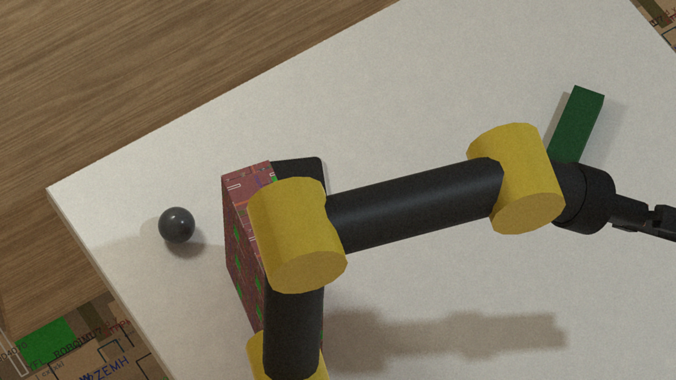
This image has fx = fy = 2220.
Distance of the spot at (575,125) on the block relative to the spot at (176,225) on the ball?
About 0.51m apart.
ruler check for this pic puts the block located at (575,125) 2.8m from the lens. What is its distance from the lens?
It's 2.8m, as stated.
